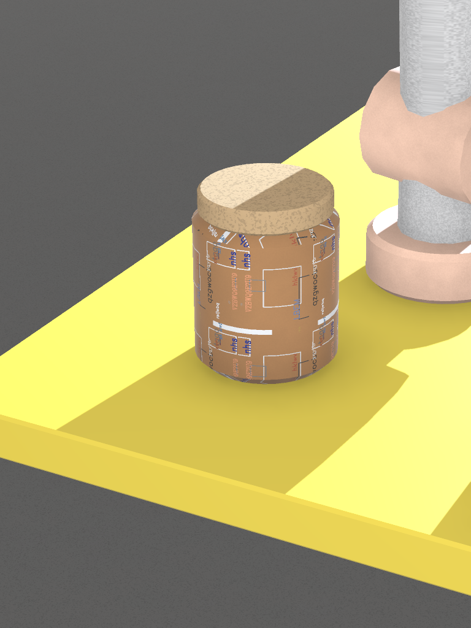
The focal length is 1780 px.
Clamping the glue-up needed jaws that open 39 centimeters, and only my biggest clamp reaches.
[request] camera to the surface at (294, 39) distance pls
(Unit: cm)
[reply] 424.7 centimeters
